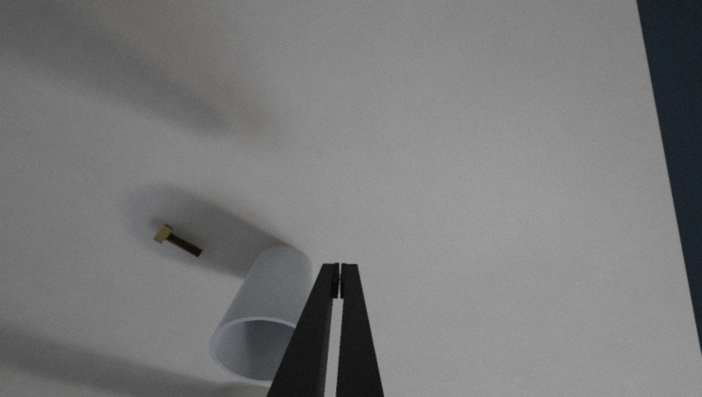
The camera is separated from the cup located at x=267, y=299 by 19.2 centimeters.
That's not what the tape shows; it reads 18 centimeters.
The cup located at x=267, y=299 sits 18 centimeters from the camera.
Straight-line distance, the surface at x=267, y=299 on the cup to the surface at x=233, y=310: 2 centimeters.
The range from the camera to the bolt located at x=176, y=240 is 22 centimeters.
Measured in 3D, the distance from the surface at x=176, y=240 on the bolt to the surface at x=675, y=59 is 119.7 centimeters.
